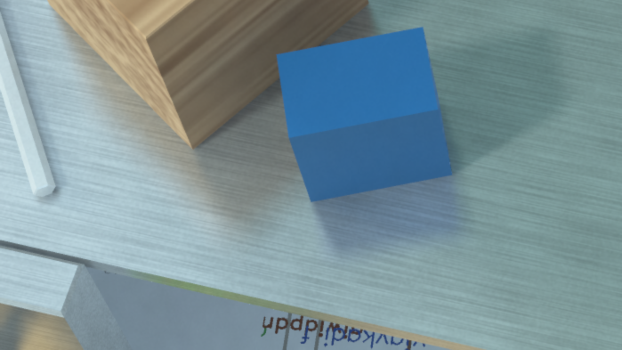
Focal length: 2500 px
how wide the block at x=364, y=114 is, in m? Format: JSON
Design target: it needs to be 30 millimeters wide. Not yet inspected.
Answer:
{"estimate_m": 0.035}
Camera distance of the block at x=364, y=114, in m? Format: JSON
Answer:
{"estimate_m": 0.572}
